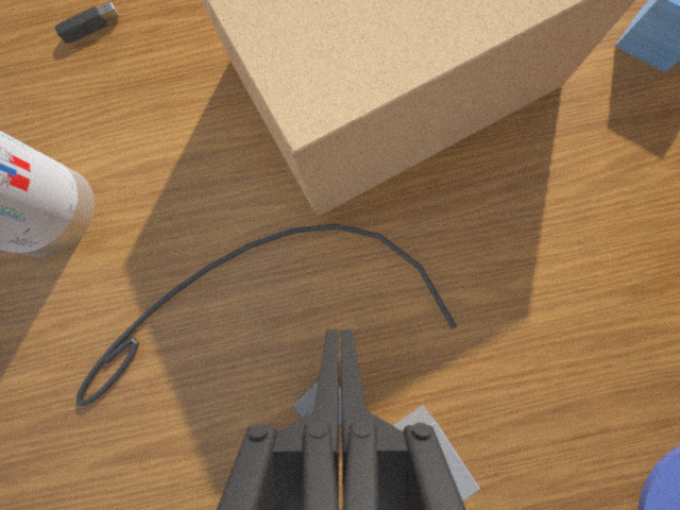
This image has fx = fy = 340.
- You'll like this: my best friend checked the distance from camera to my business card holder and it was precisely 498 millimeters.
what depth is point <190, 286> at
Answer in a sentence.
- I'd estimate 227 millimeters.
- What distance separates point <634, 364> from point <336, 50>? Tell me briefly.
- roughly 241 millimeters
